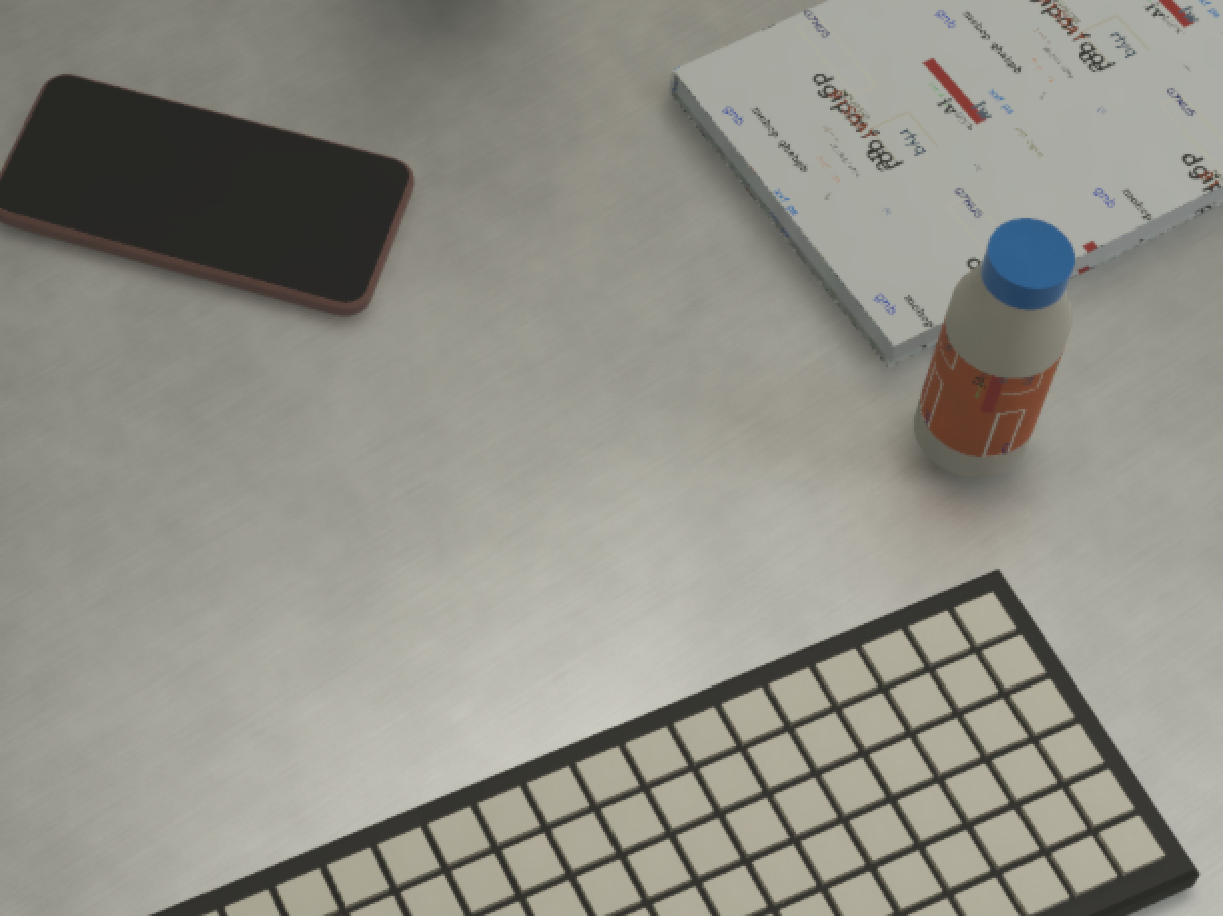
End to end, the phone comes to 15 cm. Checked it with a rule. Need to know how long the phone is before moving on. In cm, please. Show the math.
Actual size = 15.0 cm (as stated)
There's nothing to calculate: the length is 15.0 cm.
